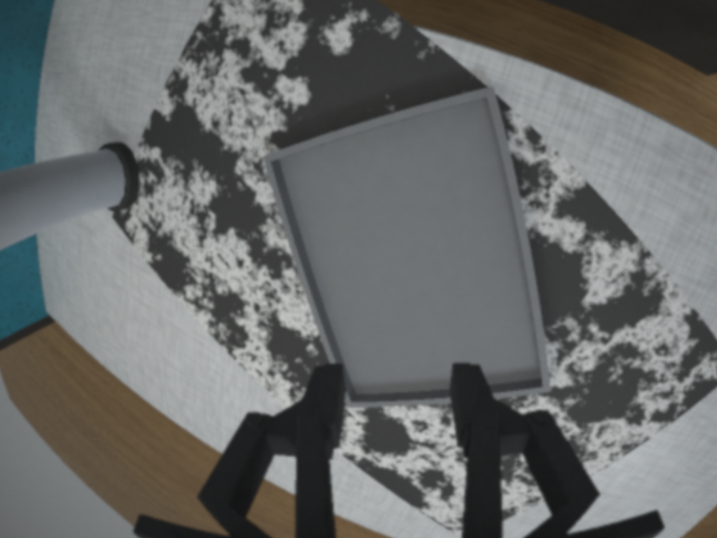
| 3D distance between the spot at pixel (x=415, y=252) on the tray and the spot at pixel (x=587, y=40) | 88.9 centimeters |
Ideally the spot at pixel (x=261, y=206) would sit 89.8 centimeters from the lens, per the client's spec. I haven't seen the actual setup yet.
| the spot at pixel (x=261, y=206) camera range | 39.3 centimeters |
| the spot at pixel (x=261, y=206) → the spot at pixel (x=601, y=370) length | 37 centimeters |
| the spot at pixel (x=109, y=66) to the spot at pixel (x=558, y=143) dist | 53.9 centimeters |
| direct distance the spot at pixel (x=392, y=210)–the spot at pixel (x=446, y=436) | 25.4 centimeters |
